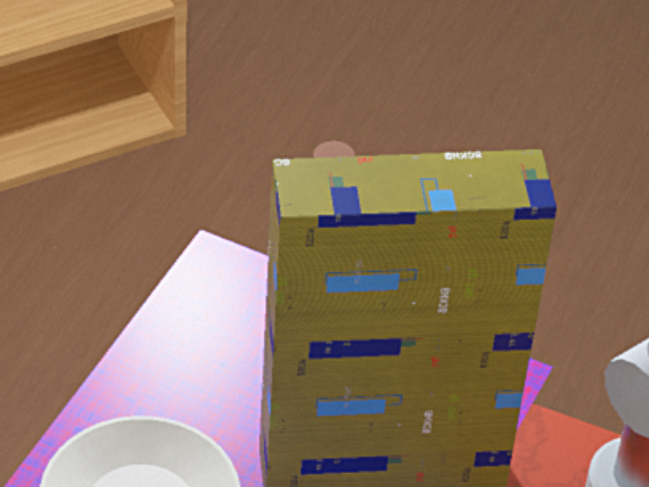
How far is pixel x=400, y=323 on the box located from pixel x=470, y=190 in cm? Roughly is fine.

12cm

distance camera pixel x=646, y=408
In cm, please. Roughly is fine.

148cm

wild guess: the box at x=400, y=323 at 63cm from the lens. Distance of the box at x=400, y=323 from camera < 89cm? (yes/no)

No

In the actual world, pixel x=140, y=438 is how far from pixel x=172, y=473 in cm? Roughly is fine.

4cm

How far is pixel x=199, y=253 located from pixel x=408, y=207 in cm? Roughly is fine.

42cm

